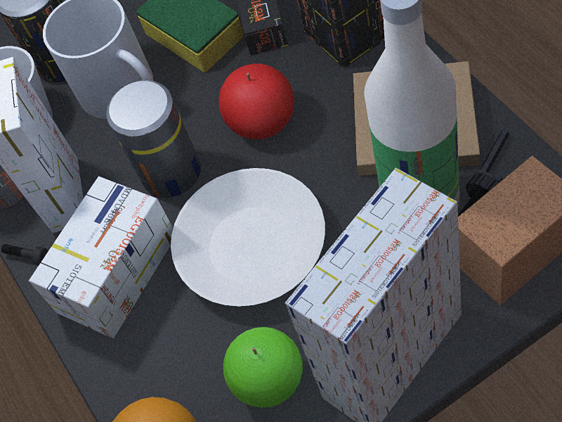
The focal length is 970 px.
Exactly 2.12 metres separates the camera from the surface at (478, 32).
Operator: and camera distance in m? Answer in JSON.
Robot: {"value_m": 2.12}
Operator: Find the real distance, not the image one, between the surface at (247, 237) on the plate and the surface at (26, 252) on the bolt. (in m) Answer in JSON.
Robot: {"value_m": 0.231}
